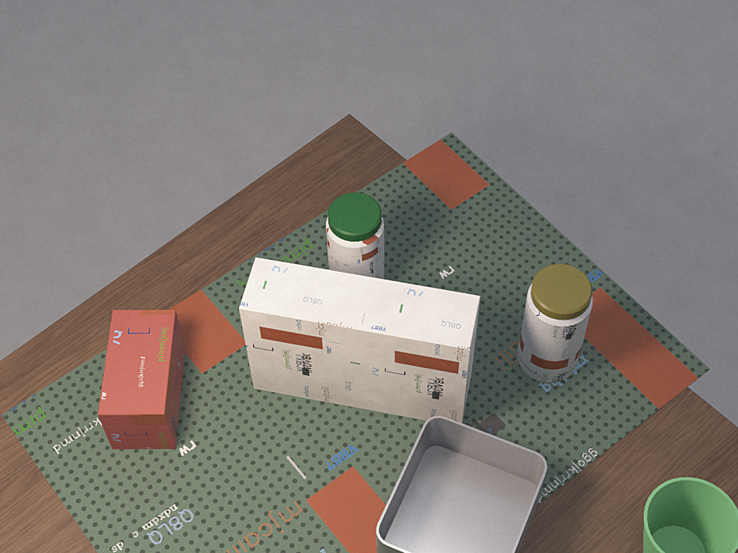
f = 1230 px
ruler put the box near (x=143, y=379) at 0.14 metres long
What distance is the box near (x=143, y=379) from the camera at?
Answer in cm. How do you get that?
True size = 14.0 cm (your figure)
Endpoints: (135, 448), (148, 310)
Size in pixels = sqrt((148 - 135)^2 + (448 - 310)^2) = 139 px
Distance = focal length * true size / size in pixels = 1230 * 14.0 / 139 = 123.9 cm
